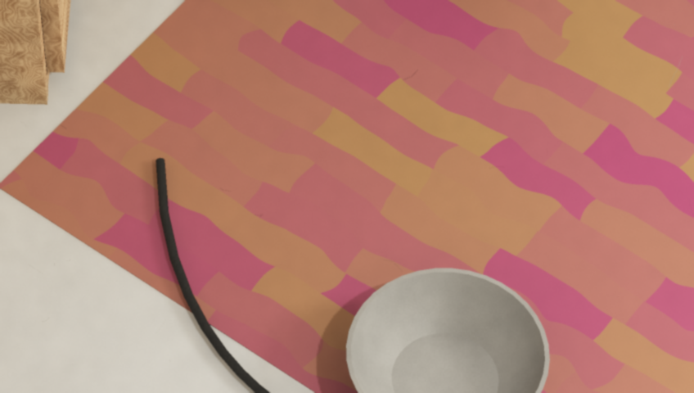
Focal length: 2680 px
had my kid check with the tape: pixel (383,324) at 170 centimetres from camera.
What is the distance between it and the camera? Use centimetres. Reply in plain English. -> The answer is 170 centimetres.
